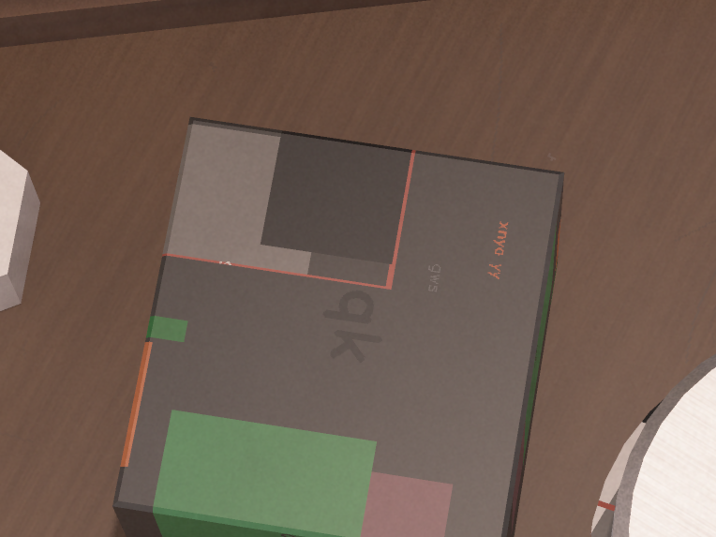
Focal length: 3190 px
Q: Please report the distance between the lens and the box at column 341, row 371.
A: Roughly 49.4 cm.
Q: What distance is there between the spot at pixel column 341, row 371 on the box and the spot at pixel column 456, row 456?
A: Roughly 2.2 cm.
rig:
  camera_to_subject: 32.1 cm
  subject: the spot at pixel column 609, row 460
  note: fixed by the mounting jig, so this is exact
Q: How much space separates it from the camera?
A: 32.1 cm.
